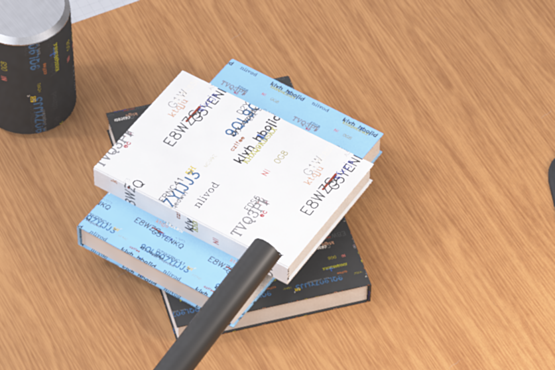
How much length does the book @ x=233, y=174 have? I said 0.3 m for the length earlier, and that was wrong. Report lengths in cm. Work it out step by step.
Depth ≈ 202.6 cm
Edges: (134, 123), (335, 226)
Apparent span = √((335 - 134)² + (226 - 123)²) = 226 px
Focal length ≈ 2720 px
True span = depth × apparent span / focal length = 202.6 × 226 / 2720 = 16.8 cm
